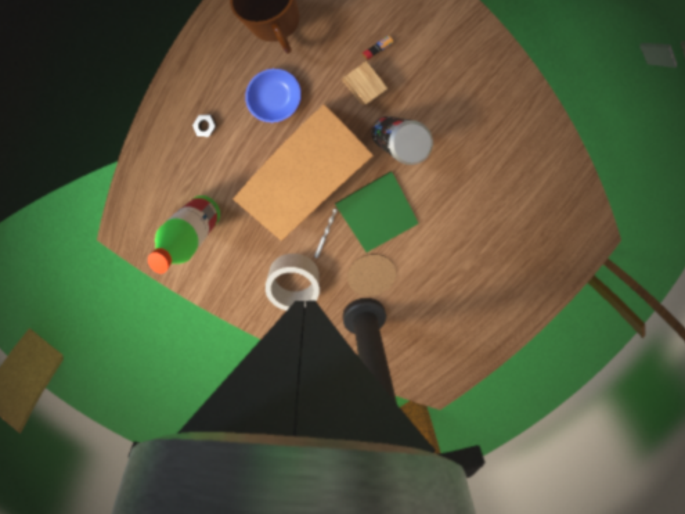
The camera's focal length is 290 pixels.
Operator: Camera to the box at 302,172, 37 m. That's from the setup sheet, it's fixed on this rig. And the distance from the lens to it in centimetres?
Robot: 37 m can't be right. It looks like about 37 cm.
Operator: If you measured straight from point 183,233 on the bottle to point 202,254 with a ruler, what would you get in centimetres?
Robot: I'd say 17 cm.
